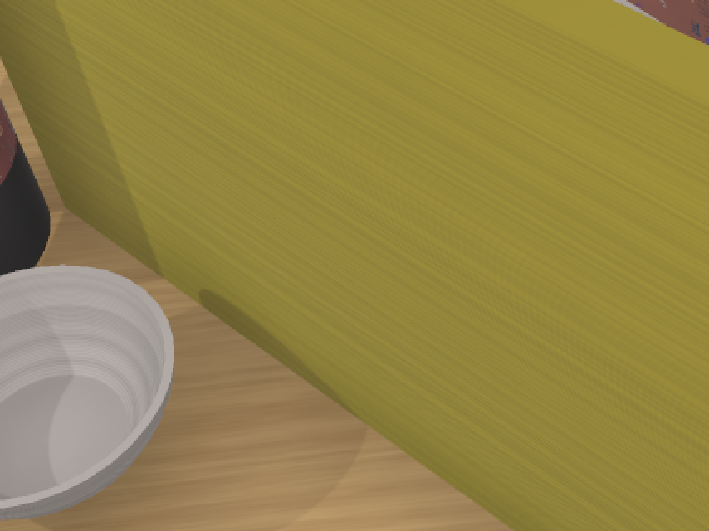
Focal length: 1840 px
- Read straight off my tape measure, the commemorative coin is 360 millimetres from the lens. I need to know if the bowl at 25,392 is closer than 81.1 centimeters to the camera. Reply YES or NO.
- YES
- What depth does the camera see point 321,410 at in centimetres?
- around 59 centimeters
